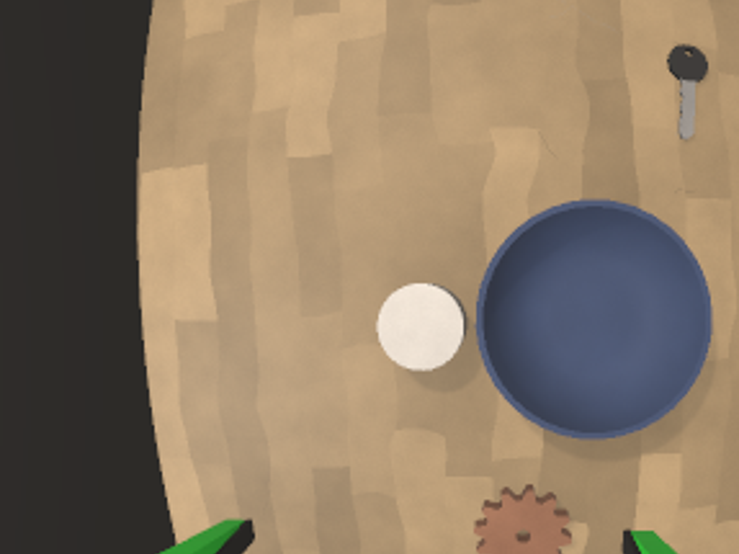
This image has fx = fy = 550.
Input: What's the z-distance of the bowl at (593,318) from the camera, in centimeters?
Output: 23.5
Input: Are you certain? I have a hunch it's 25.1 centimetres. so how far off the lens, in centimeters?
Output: 23.5
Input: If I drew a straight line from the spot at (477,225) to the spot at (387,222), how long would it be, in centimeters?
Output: 4.3
